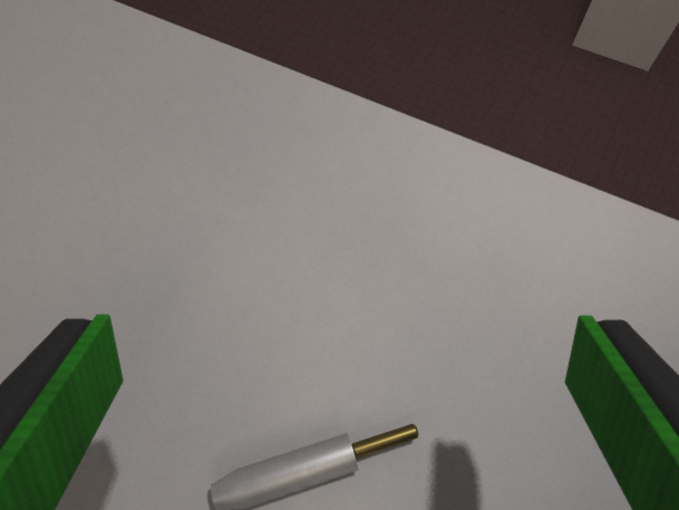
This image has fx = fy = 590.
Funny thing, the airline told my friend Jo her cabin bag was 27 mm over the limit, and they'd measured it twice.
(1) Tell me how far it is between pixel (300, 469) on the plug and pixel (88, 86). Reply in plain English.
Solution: Straight-line distance, pixel (300, 469) on the plug to pixel (88, 86): 159 mm.
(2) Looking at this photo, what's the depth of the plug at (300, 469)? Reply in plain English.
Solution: The depth of the plug at (300, 469) is 148 mm.
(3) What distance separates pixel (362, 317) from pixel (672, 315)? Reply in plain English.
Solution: The straight-line distance between pixel (362, 317) and pixel (672, 315) is 93 mm.
